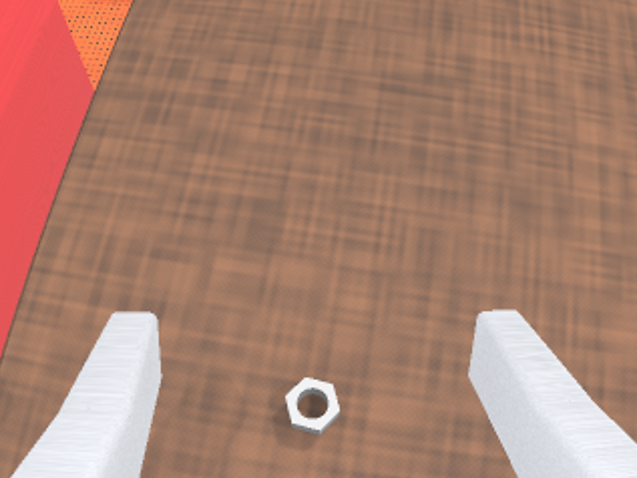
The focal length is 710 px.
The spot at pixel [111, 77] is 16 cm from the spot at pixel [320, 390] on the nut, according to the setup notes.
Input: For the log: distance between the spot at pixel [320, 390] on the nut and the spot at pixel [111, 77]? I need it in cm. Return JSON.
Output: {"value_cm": 16}
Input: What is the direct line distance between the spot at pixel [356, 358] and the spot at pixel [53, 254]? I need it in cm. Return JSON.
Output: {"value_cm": 12}
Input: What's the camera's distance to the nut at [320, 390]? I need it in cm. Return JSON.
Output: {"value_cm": 22}
